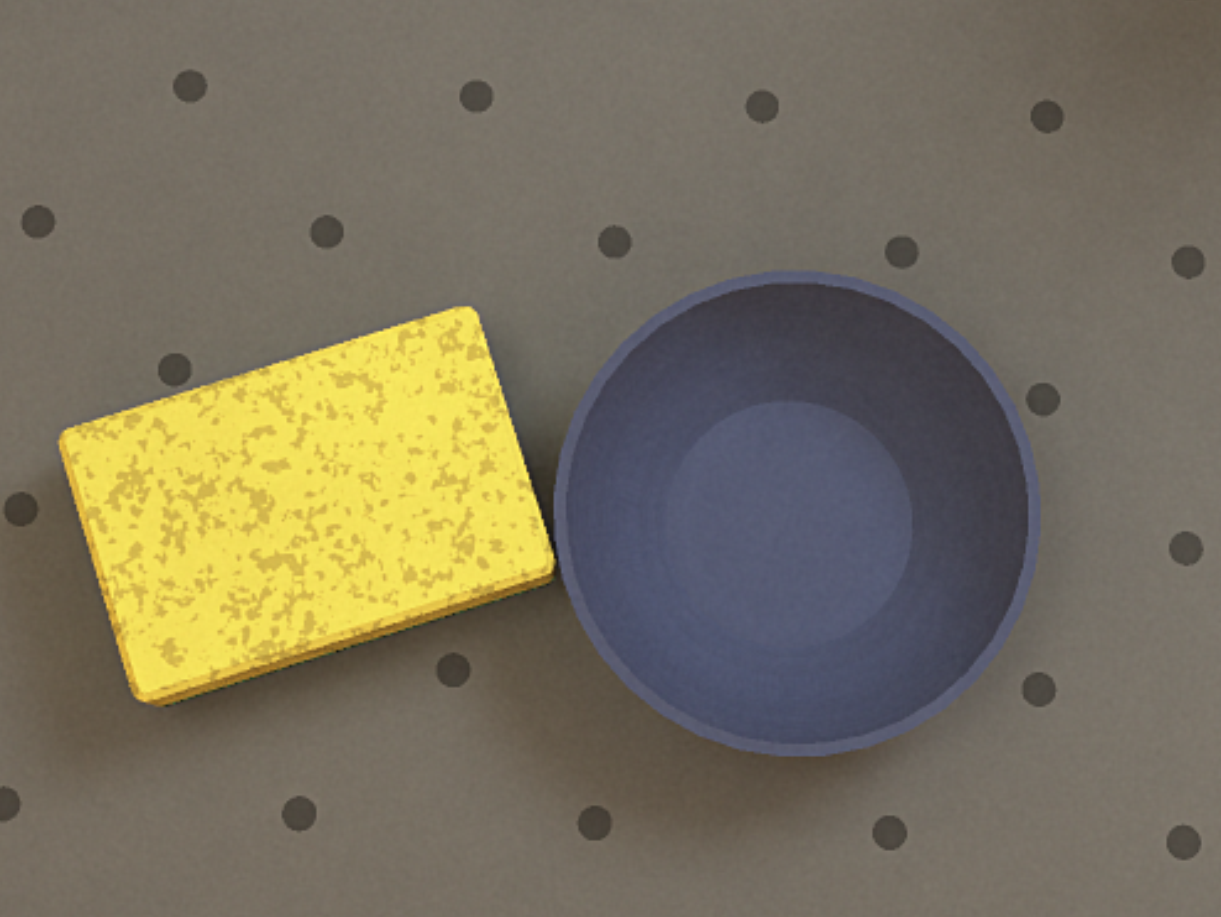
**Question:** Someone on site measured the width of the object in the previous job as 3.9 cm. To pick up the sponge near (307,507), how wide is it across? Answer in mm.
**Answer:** 70

